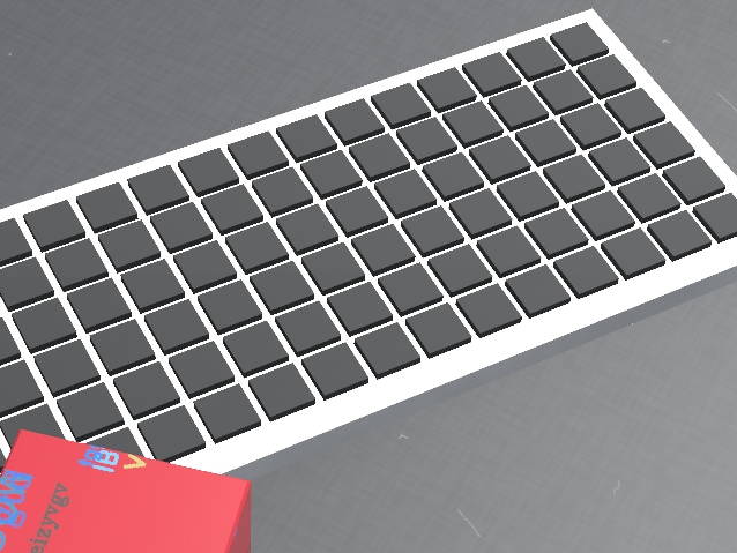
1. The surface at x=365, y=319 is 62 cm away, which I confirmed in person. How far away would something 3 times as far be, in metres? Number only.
1.86
